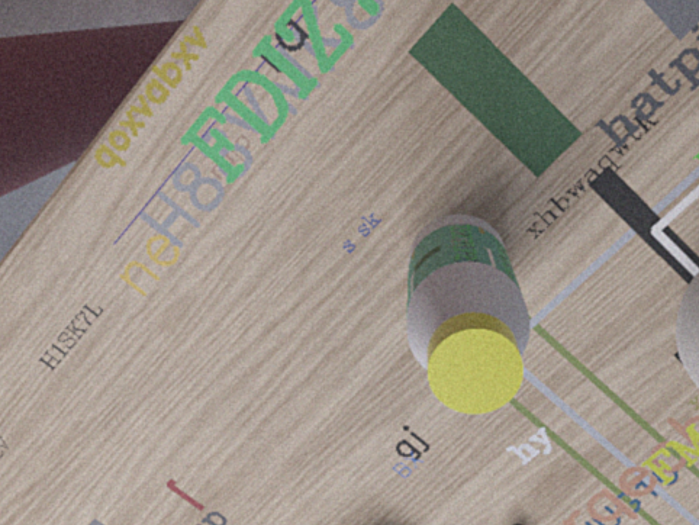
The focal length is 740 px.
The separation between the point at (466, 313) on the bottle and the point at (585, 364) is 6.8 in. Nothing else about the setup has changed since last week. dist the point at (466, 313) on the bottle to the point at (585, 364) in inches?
From what you told me, 6.8 in.

